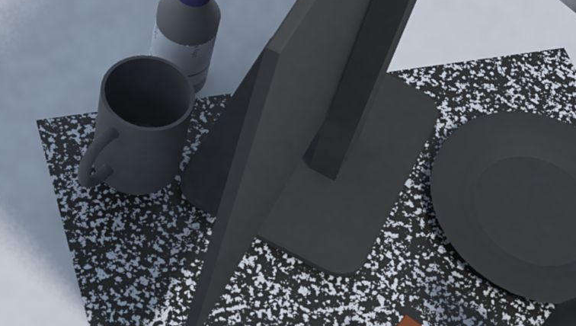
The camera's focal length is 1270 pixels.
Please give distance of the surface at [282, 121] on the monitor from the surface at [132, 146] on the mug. About 25.8cm.
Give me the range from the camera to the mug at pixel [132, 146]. About 99.7cm.
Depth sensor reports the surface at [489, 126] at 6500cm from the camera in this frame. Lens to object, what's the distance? Roughly 115.3cm. The 6500cm figure must have the wrong number or unit.
